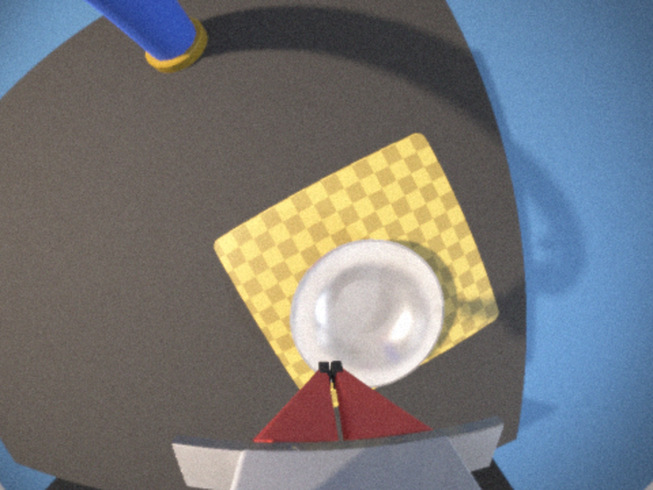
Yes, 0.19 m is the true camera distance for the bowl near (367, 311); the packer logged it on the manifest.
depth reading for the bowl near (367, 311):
0.19 m
